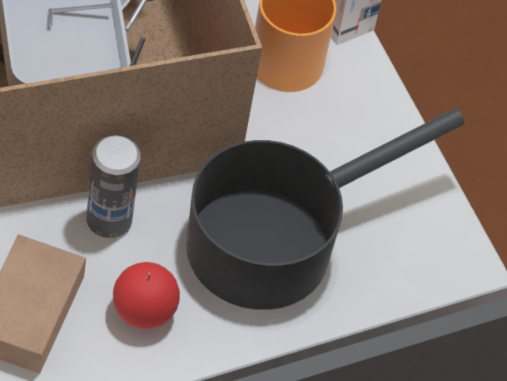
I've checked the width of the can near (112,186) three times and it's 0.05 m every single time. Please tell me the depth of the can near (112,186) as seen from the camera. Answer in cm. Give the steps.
True span = 5.0 cm (as stated)
Endpoints: (89, 184), (135, 190)
Apparent span = sqrt((135 - 89)^2 + (190 - 184)^2) = 46 px
Focal length ≈ 2400 px
Distance from the camera = focal length * true span / apparent span = 2400 * 5.0 / 46 = 260.9 cm
